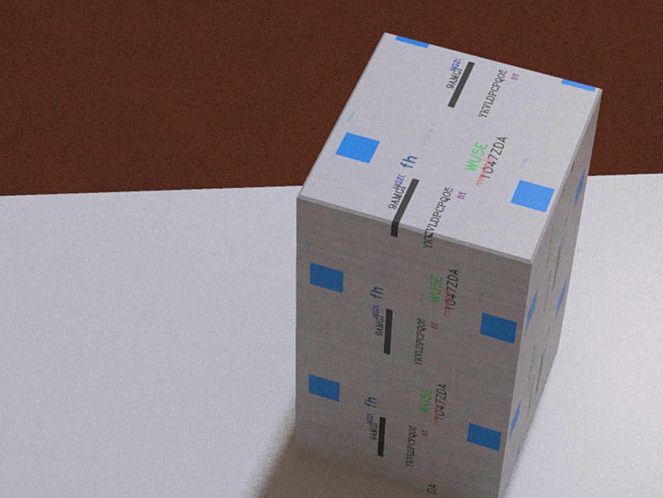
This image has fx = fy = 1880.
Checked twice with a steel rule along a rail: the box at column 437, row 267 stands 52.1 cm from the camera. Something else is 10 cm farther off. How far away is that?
It works out to 62.1 cm.
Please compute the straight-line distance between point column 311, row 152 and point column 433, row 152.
It comes to 108.2 cm.
